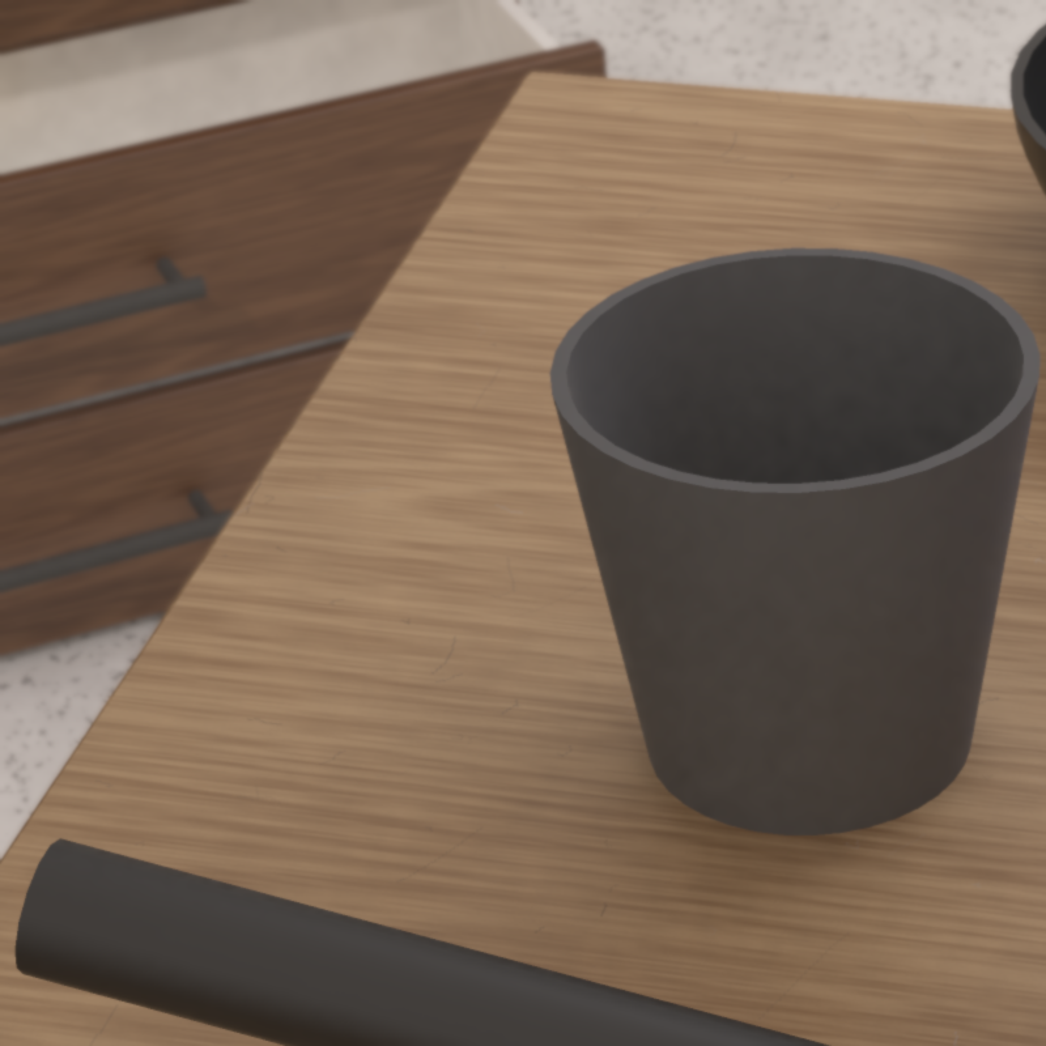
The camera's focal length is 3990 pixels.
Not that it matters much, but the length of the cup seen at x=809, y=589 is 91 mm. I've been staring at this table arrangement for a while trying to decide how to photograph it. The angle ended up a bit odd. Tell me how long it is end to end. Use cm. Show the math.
True size = 9.1 cm (your figure)
So the length is 9.1 cm.
